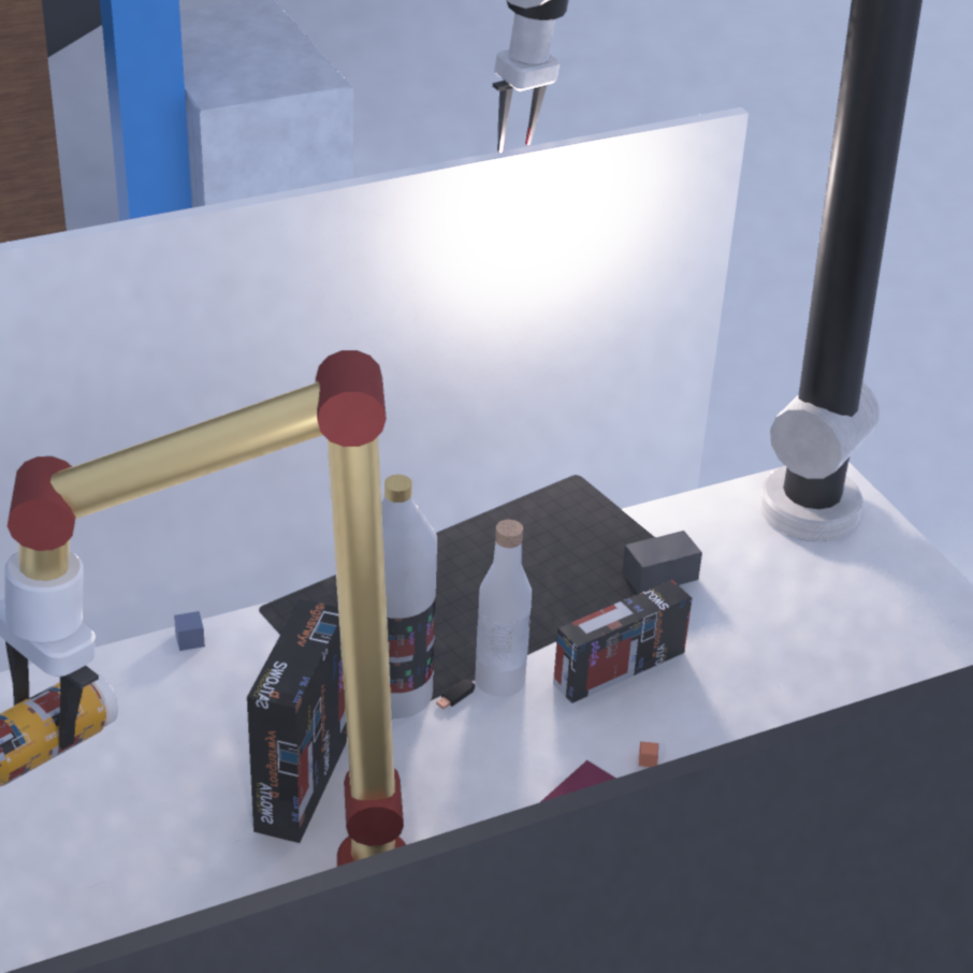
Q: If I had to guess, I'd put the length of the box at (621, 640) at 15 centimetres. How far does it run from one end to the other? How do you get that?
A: Distance ≈ 217.0 cm
Endpoints: (554, 670), (689, 610)
Span in the image = √((689 - 554)² + (670 - 610)²) = 148 px
Focal length ≈ 1840 px
Actual span = distance × span in the image / focal length = 217.0 × 148 / 1840 = 17.5 cm
